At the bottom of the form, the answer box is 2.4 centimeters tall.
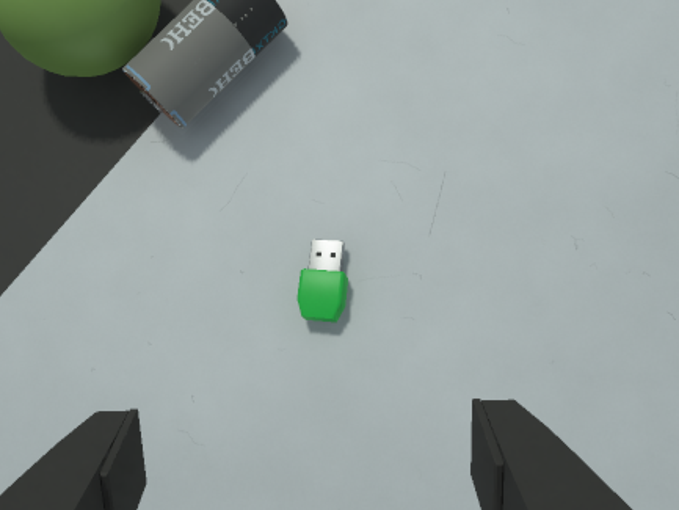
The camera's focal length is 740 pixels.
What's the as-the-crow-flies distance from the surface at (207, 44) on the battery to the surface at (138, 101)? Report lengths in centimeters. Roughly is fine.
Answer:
Estimated: 5 centimeters.
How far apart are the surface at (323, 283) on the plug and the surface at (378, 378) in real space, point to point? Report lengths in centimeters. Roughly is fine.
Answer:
I'd say 4 centimeters.
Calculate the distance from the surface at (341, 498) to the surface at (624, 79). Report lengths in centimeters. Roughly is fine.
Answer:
That's roughly 18 centimeters.
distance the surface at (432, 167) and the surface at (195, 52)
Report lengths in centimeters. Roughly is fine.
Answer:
They're about 10 centimeters apart.
